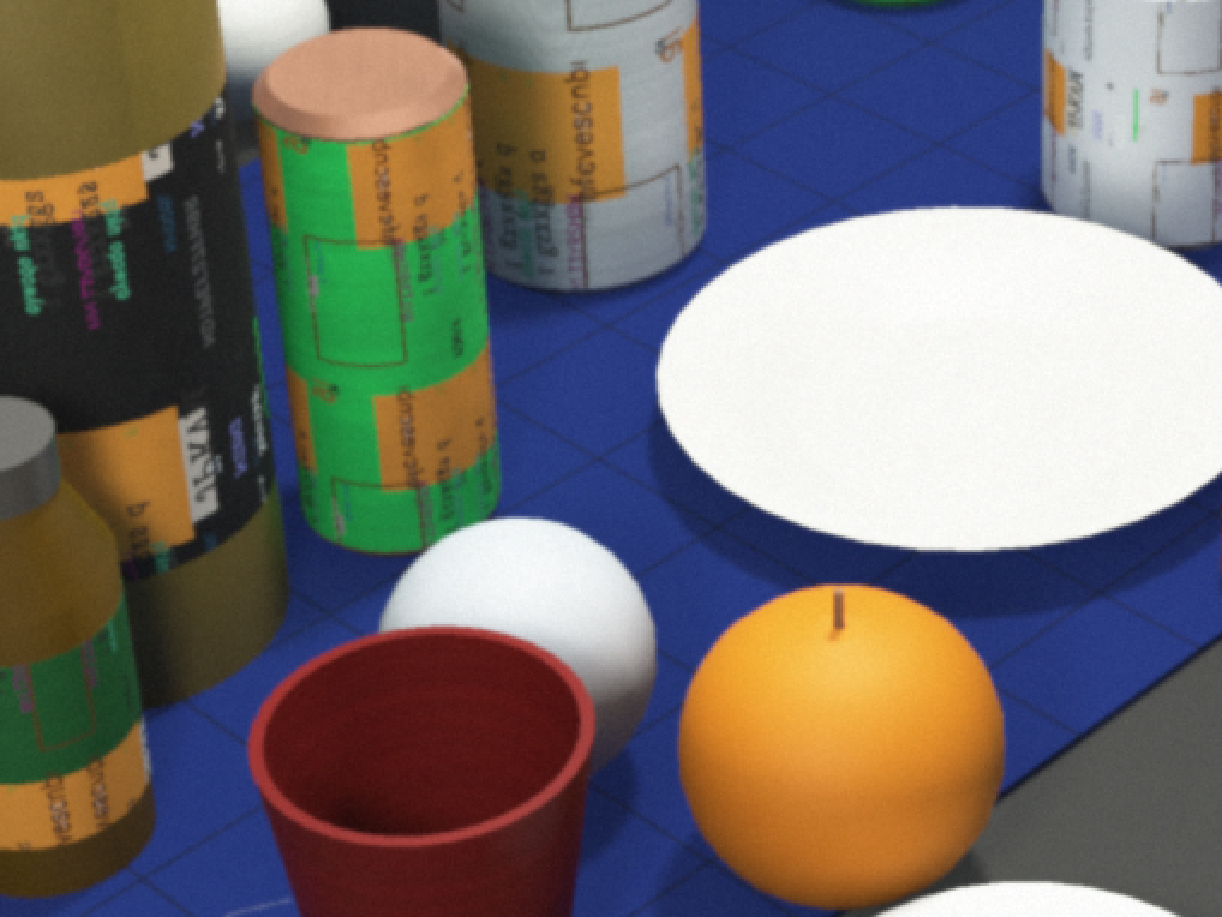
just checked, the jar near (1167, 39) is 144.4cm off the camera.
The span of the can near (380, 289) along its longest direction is 19.3cm.
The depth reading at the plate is 141.8cm.
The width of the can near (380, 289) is 7.3cm.
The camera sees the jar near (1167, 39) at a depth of 144.4cm.
